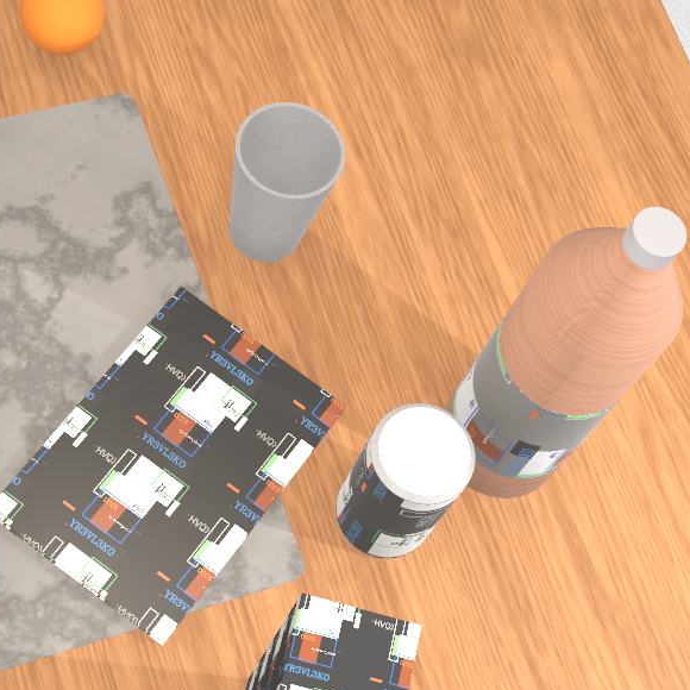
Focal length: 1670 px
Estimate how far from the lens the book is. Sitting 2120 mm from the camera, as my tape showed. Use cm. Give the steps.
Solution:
Distance from the camera ≈ 212.0 cm (your figure)
There's nothing to calculate: the depth is 212.0 cm.
